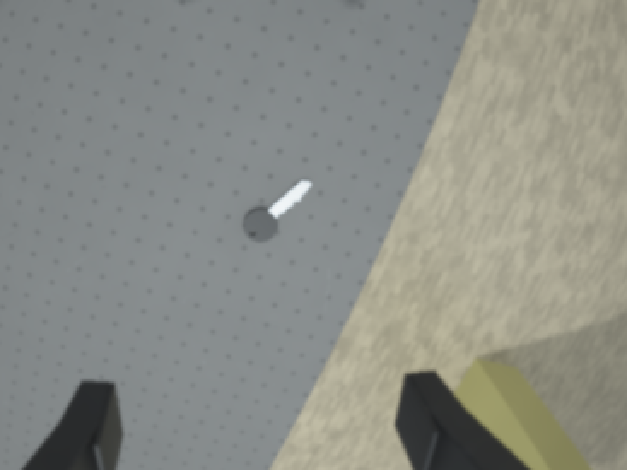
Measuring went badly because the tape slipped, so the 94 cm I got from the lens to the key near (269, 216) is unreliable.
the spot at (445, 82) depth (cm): 30.3
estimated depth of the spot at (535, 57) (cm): 124.5
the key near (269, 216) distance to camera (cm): 31.3
